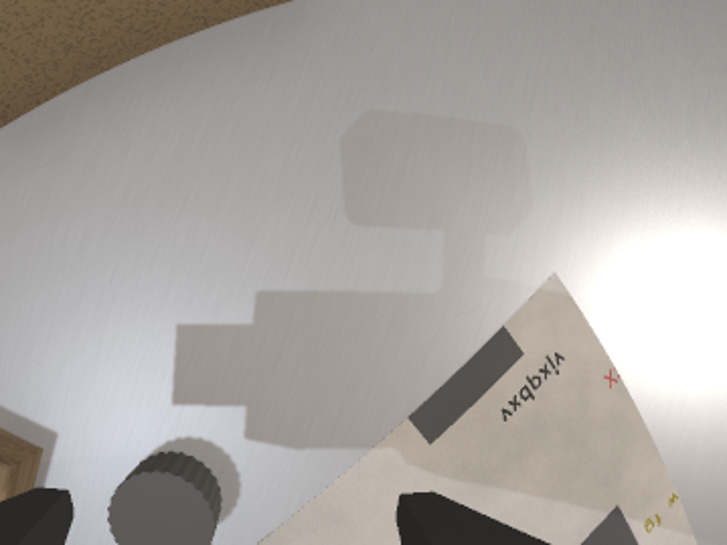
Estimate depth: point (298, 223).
17.2 cm

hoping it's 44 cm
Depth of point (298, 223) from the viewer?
17.2 cm

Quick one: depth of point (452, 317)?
17.9 cm

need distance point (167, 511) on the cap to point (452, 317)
12.2 cm

